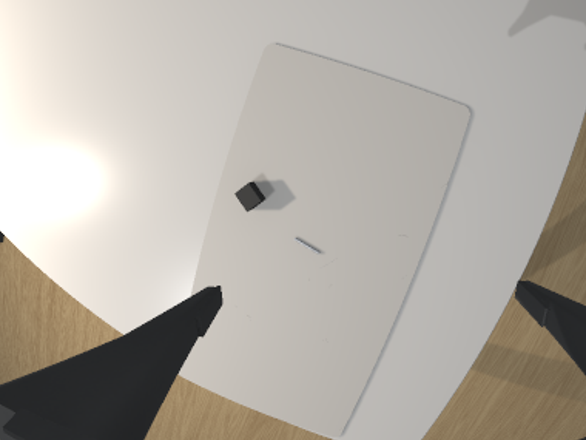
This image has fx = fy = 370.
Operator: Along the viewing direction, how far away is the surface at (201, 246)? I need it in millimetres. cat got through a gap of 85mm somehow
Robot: 425mm
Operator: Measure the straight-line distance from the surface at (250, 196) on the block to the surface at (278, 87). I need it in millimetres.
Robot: 119mm
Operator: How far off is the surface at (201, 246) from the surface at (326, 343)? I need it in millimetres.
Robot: 181mm
